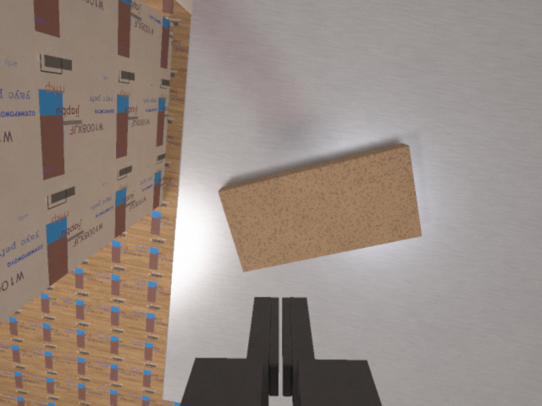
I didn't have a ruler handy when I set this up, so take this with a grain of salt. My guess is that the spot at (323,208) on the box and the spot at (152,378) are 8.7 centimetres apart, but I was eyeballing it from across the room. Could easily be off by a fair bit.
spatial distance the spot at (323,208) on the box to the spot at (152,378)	163.2 centimetres
